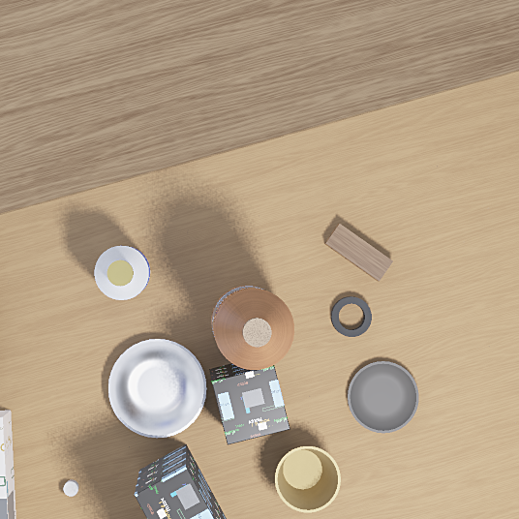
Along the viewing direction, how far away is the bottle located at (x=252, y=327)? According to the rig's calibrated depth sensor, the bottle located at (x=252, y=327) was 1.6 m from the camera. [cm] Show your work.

Distance from the camera = 160.0 cm (your figure)
There's nothing to calculate: the depth is 160.0 cm.
